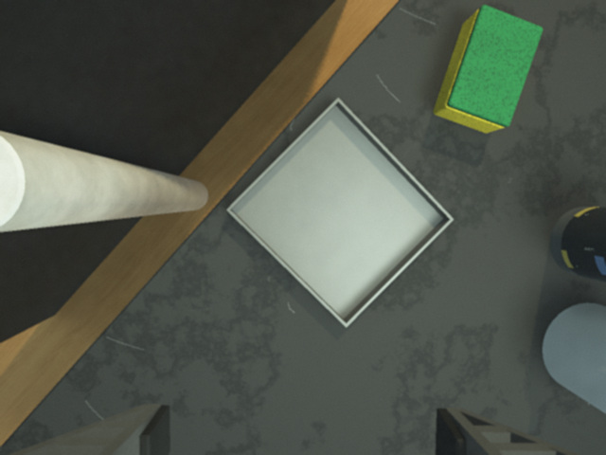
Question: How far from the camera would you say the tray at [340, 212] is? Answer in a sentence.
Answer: The camera sees the tray at [340, 212] at a depth of 363 millimeters.

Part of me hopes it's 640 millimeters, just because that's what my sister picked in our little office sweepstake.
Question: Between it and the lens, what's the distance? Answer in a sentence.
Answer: Seen from the camera, the tray at [340, 212] lies at a depth of 363 millimeters.

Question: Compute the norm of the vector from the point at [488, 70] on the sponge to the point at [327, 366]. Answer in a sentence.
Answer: The Euclidean distance from the point at [488, 70] on the sponge to the point at [327, 366] measures 292 millimeters.

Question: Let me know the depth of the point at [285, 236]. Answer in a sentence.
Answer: The depth at the point at [285, 236] is 361 millimeters.

